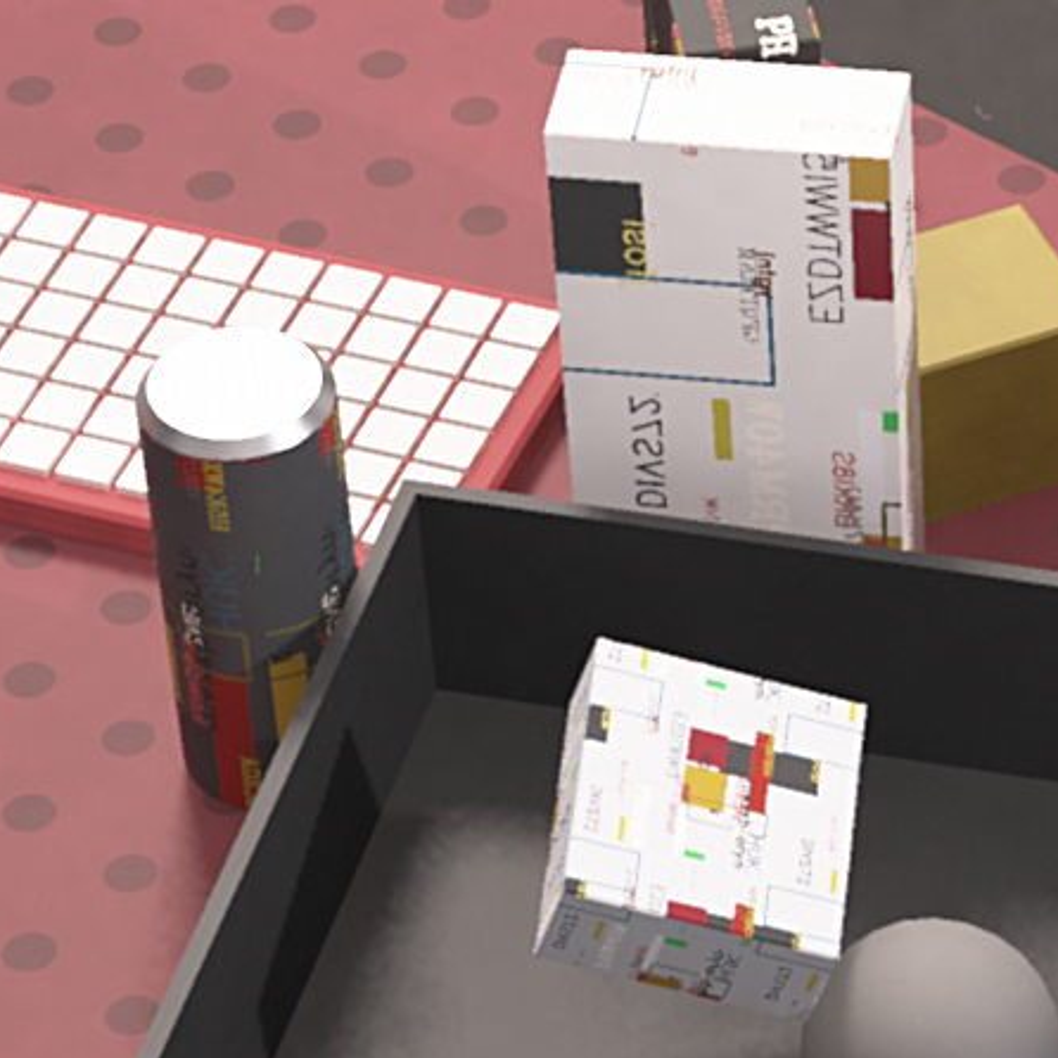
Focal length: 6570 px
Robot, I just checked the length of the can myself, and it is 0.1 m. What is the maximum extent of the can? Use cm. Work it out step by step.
Actual size ≈ 10.0 cm (from the question)
So the length is 10.0 cm.
